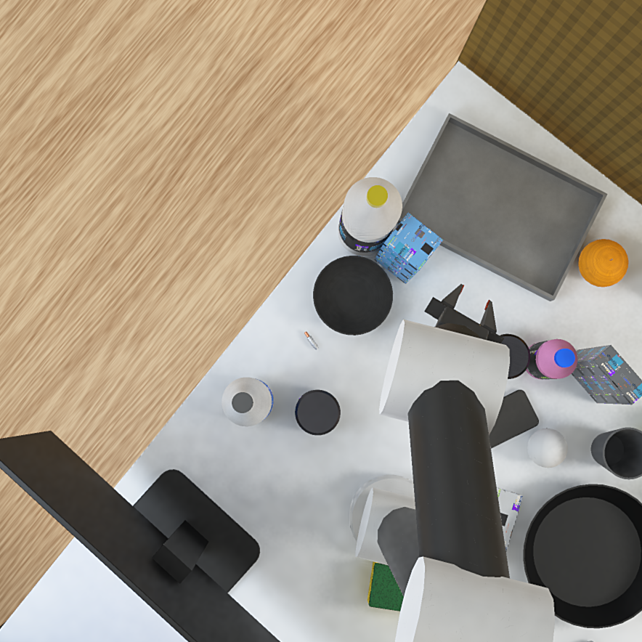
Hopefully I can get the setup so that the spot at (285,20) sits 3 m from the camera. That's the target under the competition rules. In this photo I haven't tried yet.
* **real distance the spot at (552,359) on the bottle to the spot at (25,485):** 0.83 m
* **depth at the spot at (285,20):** 2.64 m
